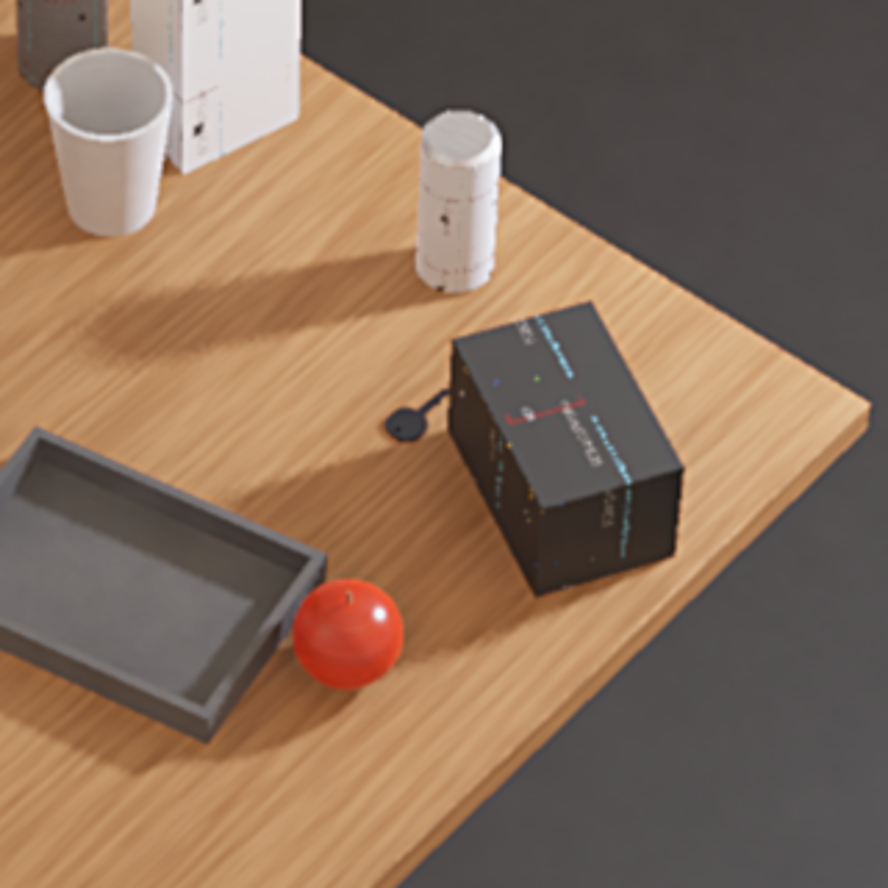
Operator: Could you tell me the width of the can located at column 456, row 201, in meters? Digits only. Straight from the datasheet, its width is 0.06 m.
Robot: 0.06
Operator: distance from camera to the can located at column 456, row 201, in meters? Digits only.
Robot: 4.26
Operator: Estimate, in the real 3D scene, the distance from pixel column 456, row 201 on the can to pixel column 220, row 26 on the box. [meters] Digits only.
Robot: 0.25
